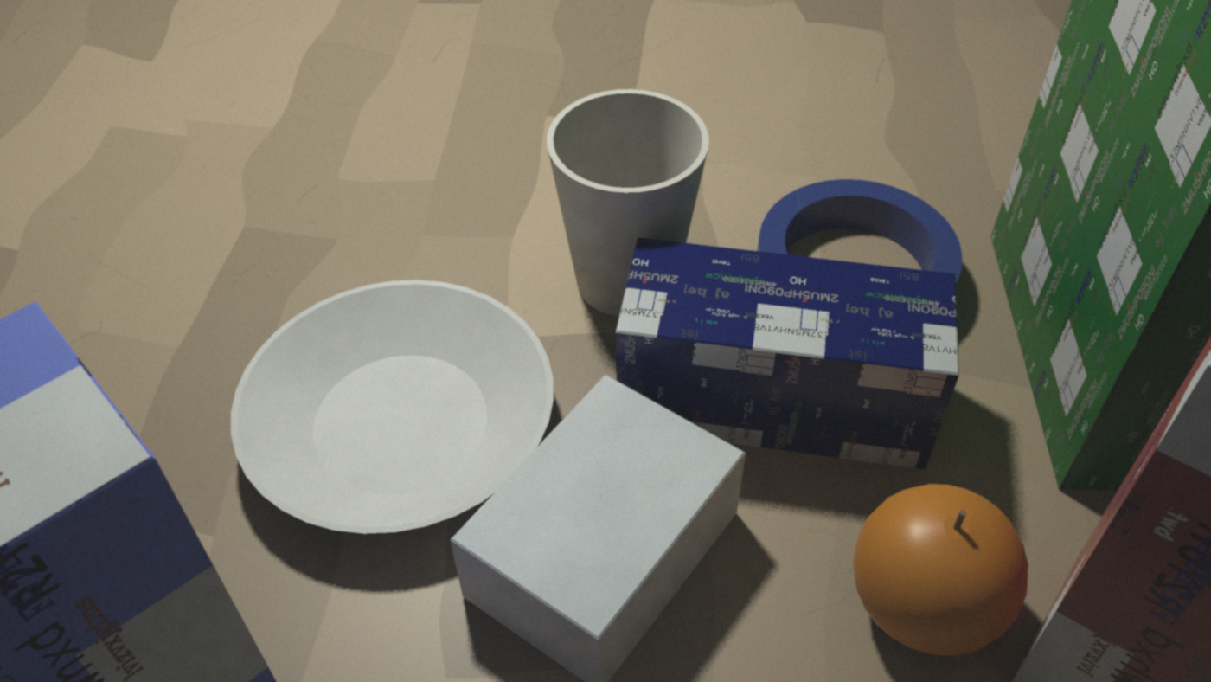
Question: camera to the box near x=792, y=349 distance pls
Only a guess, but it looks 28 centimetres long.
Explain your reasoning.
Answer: Physical span ≈ 14.1 cm
Edges: (617, 328), (958, 374)
Span in the image = sqrt((958 - 617)^2 + (374 - 328)^2) = 344 px
Focal length ≈ 1120 px
Depth = focal length * physical span / span in the image = 1120 * 14.1 / 344 = 45.9 cm
